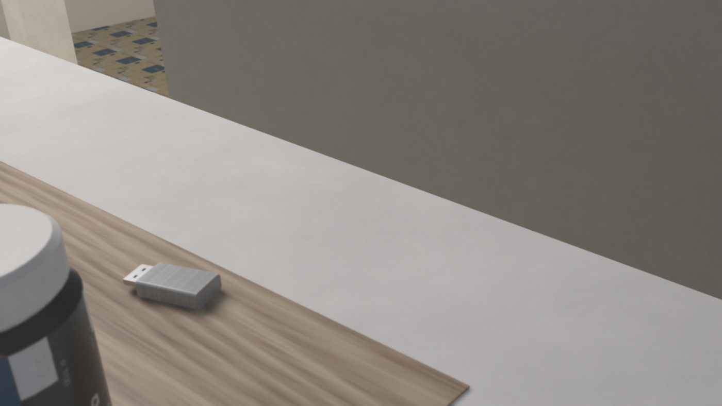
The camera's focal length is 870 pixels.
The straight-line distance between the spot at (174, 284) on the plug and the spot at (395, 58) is 448 mm.
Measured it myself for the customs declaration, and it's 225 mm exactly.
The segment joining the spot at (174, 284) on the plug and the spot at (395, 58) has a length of 225 mm.
